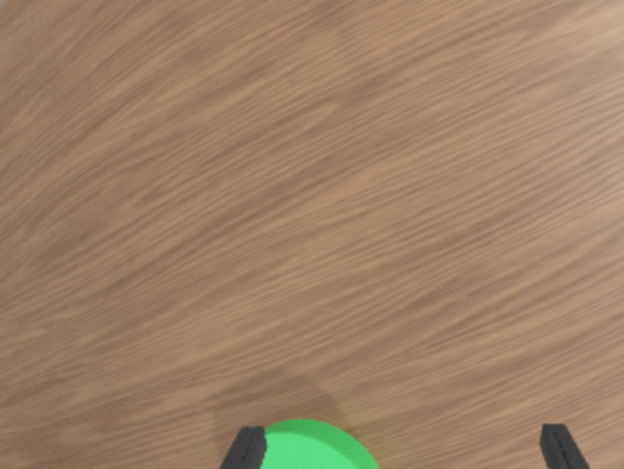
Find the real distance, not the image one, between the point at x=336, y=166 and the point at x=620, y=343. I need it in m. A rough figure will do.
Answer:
Around 0.14 m, point to point.
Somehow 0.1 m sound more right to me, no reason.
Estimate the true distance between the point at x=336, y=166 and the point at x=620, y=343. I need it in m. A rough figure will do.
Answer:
About 0.14 m, straight-line.
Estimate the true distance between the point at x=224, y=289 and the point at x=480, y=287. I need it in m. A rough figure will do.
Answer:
I get 0.11 m.
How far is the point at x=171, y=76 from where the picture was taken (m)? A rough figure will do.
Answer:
The depth is 0.24 m.
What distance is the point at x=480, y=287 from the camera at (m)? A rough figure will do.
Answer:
I'd estimate 0.19 m.
